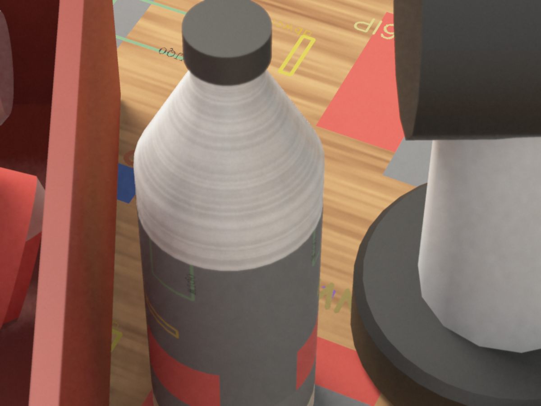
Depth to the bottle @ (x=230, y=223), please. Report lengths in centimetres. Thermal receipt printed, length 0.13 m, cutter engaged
56.4
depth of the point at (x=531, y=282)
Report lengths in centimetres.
63.8
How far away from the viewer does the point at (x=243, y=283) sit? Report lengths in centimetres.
58.7
